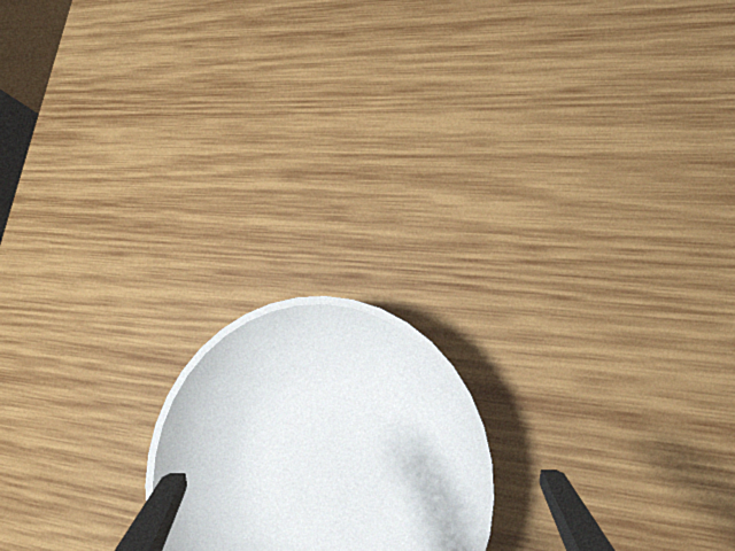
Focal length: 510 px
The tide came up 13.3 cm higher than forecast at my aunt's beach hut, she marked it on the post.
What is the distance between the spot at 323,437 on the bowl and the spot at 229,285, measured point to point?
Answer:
8.3 cm.
